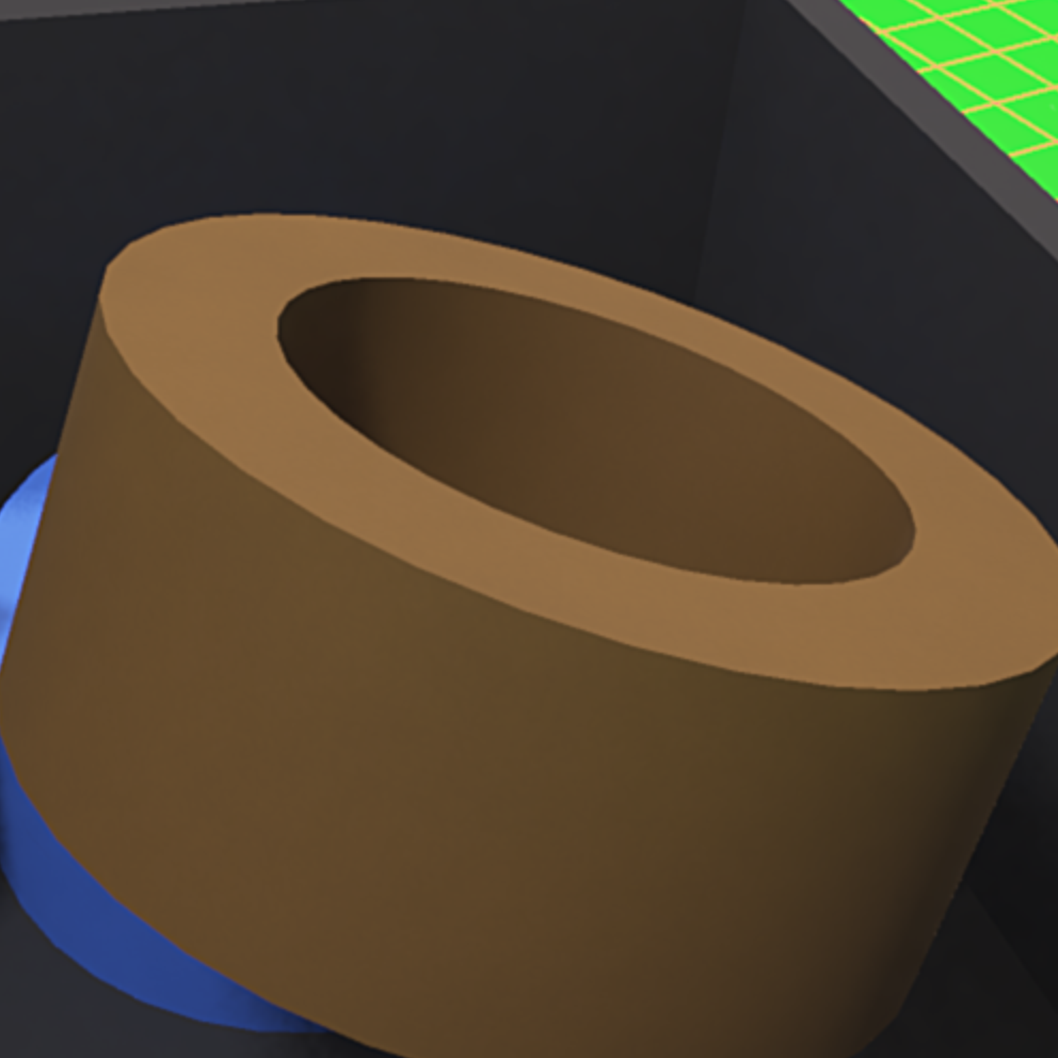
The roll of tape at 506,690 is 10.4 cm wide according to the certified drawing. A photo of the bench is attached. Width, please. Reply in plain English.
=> 10.4 cm
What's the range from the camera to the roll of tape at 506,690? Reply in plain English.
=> 18.6 cm from the camera.
